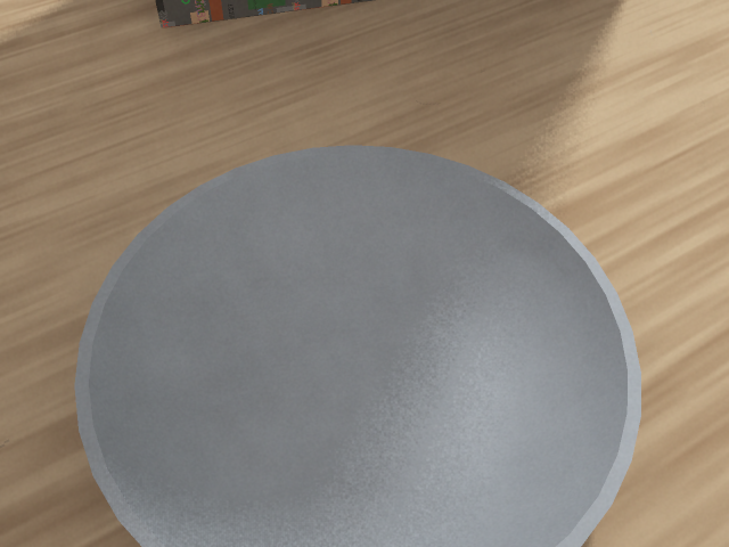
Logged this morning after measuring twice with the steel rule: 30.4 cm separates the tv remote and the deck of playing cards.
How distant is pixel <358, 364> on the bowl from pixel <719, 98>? Around 17 cm, point to point.
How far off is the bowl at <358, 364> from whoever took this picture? Around 19.4 cm.
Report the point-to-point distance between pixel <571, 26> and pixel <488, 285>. That's roughly 13.9 cm.
